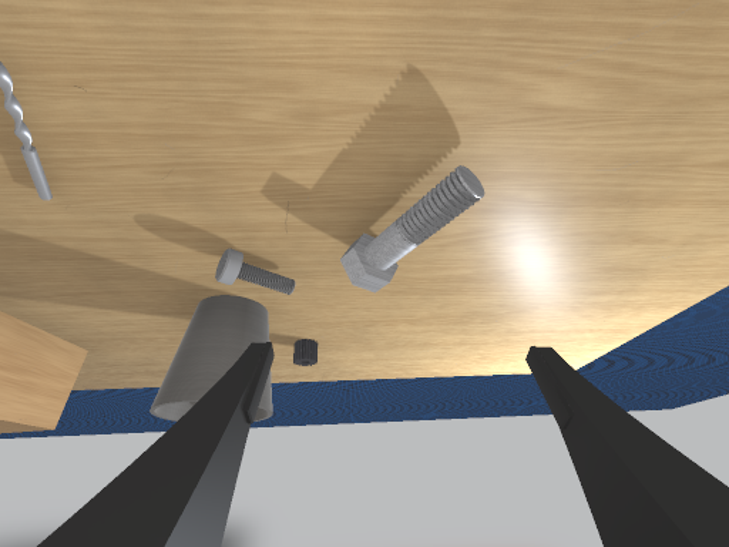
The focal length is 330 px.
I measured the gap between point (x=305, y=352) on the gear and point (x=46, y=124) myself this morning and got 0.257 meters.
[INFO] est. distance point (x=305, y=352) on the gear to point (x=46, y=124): 0.257 meters
